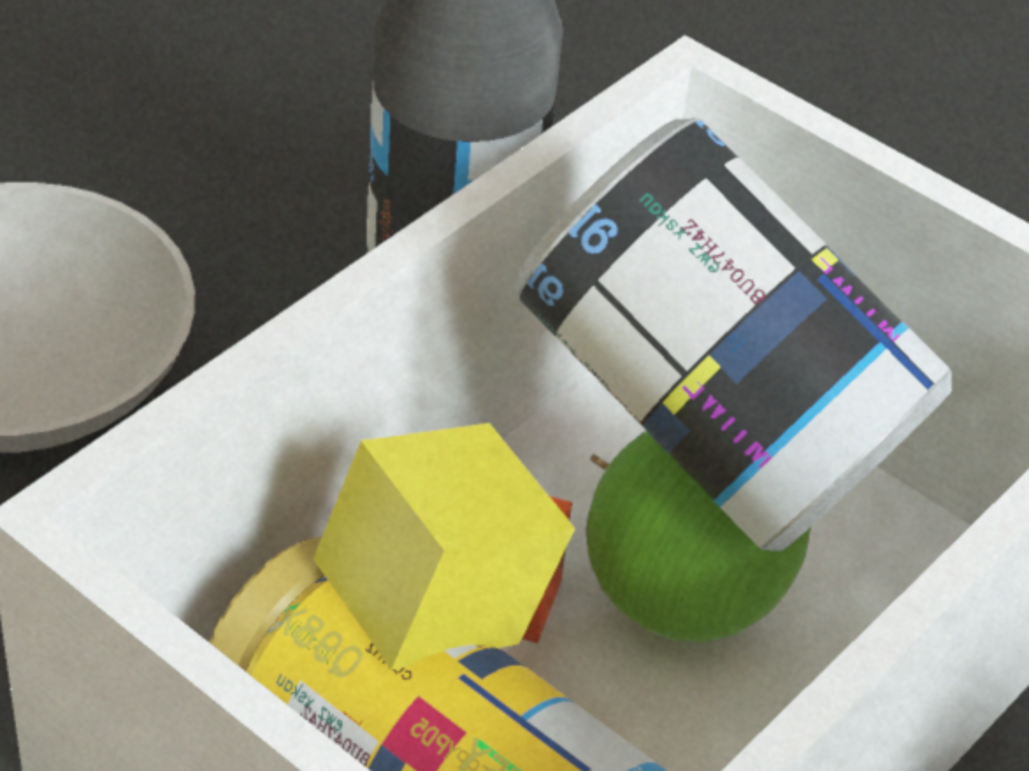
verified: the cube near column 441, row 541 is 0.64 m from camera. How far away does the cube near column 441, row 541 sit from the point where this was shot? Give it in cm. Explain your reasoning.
Depth = 64.0 cm (from the question)
There's nothing to calculate: the depth is 64.0 cm.
